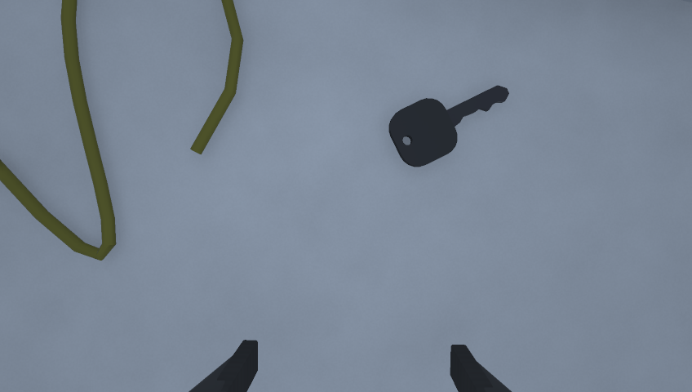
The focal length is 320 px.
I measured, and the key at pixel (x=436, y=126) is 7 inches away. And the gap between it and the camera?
According to the information above, 7 inches.
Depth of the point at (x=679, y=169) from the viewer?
7.3 inches.
